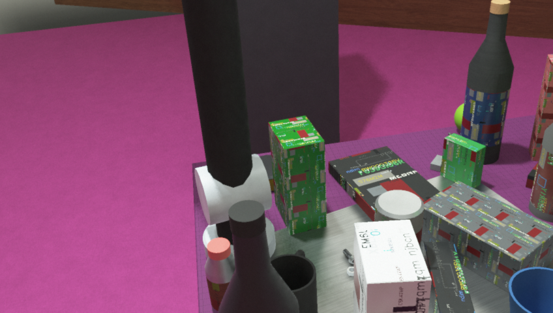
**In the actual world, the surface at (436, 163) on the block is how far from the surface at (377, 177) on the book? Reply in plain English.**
Somewhere around 129 millimeters.

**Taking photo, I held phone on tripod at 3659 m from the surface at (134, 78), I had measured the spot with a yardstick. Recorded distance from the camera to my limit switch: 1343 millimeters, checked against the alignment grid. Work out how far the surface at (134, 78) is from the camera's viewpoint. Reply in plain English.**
3659 m can't be right. It looks like about 3659 millimeters.

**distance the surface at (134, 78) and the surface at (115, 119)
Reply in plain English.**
I get 624 millimeters.

